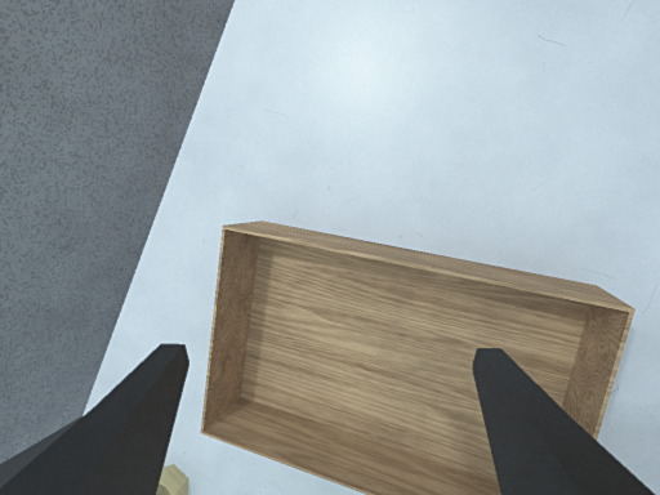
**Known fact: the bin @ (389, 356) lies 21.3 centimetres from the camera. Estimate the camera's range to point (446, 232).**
19.9 centimetres

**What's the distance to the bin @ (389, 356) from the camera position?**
21.3 centimetres

